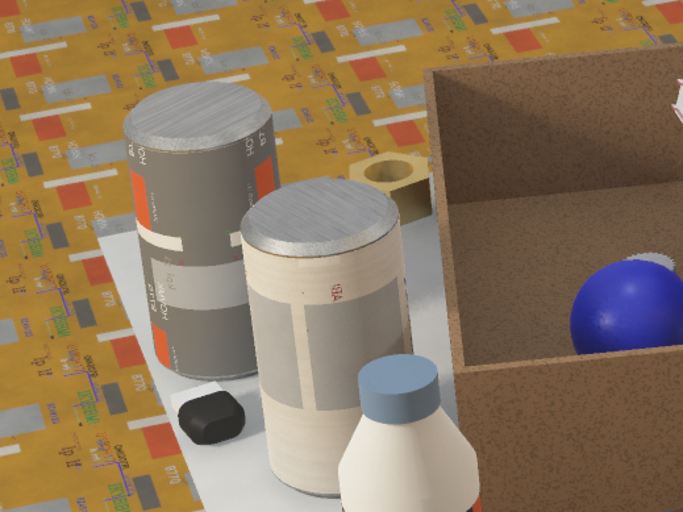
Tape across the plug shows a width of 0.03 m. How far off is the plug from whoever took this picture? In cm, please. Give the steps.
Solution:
Actual size = 3.0 cm, as given
Endpoints: (179, 423), (238, 404)
Size in pixels = sqrt((238 - 179)**2 + (423 - 404)**2) = 62 px
Focal length ~ 3490 px
Depth = focal length * actual size / size in pixels = 3490 * 3.0 / 62 = 168.9 cm
